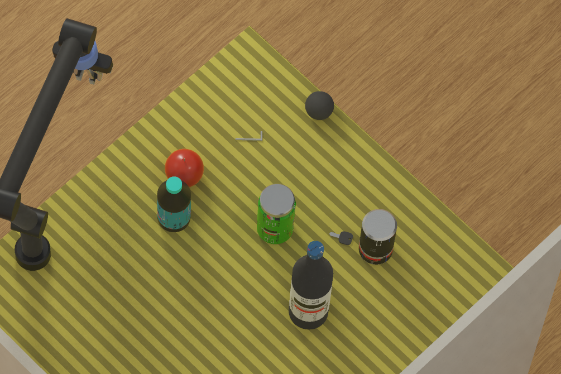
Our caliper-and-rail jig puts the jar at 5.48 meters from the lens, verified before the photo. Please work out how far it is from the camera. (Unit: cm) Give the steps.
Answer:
Distance: about 548.0 cm (your figure)
There's nothing to calculate: the depth is 548.0 cm.
